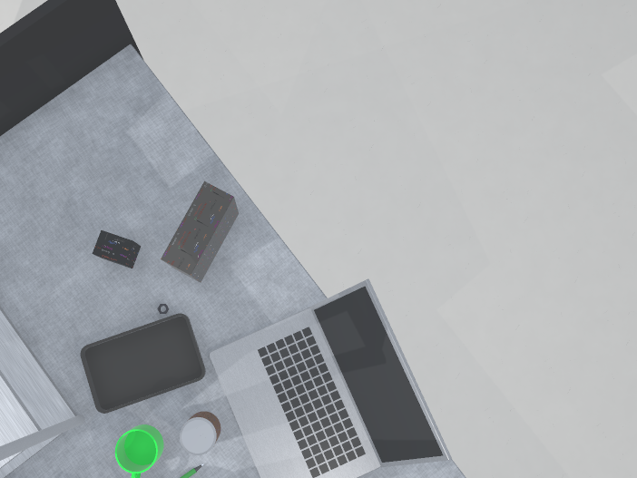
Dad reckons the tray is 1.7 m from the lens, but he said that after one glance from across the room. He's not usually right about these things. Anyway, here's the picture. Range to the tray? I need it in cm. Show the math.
Physical span ≈ 13.6 cm
Opposite edges: (130, 329), (153, 395)
Span in the image = √((153 - 130)² + (395 - 329)²) = 70 px
Focal length ≈ 770 px
Depth = focal length · physical span / span in the image = 770 · 13.6 / 70 = 149.6 cm
